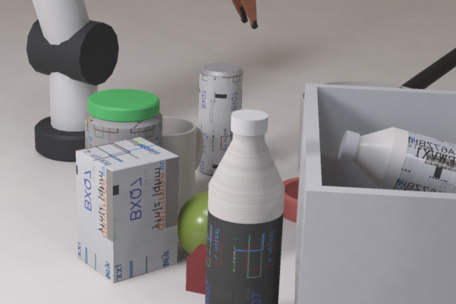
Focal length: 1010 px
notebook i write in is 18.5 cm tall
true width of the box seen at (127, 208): 10 cm
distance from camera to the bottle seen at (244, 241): 82.4 cm
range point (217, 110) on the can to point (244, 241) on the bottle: 41.8 cm
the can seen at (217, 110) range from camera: 121.9 cm
